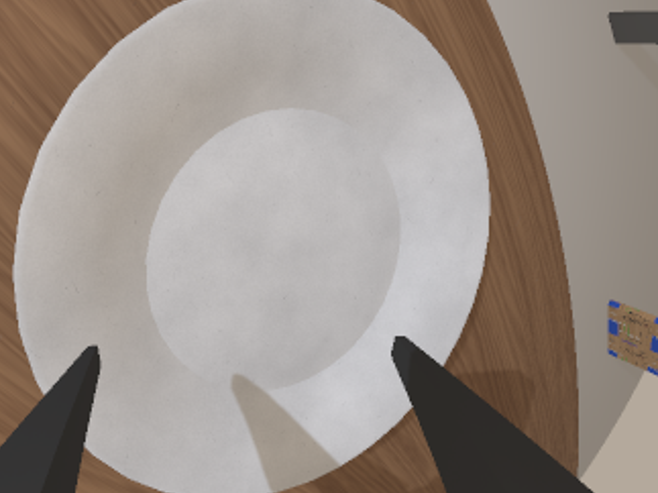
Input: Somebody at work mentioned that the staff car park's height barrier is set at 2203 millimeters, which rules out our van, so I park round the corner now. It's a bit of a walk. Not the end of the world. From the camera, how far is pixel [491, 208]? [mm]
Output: 253
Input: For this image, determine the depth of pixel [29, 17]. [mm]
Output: 104
